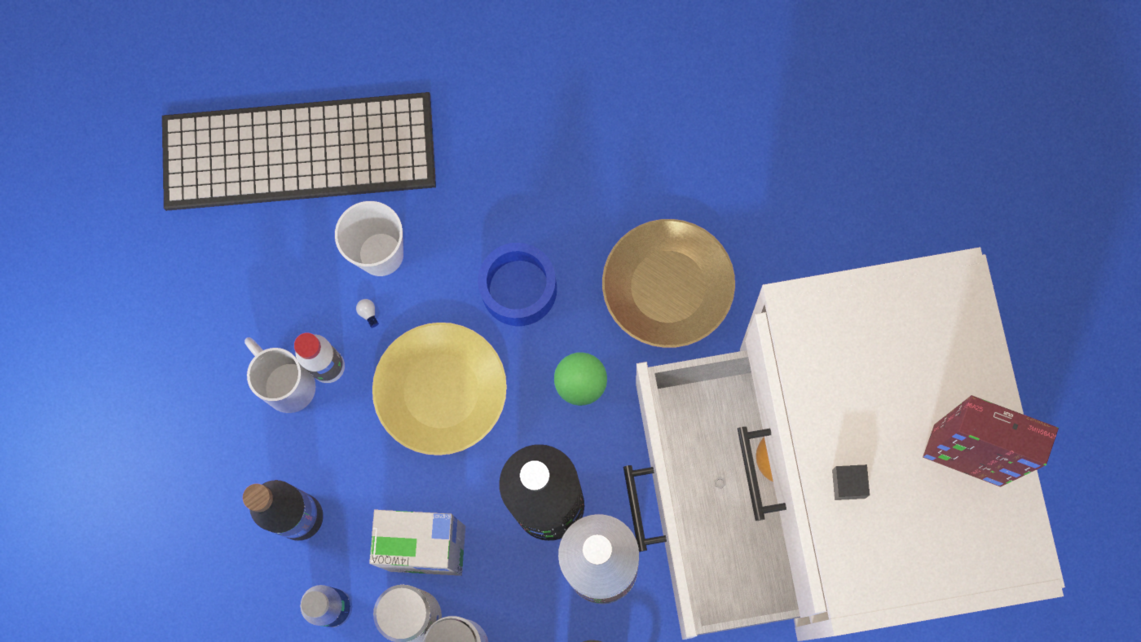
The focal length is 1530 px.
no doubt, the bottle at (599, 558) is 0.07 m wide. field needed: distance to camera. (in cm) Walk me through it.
Real span ≈ 7.0 cm (from the question)
Endpoints: (568, 582), (632, 534)
Span in the image = sqrt((632 - 568)^2 + (582 - 534)^2) = 80 px
Distance = focal length * real span / span in the image = 1530 * 7.0 / 80 = 133.9 cm
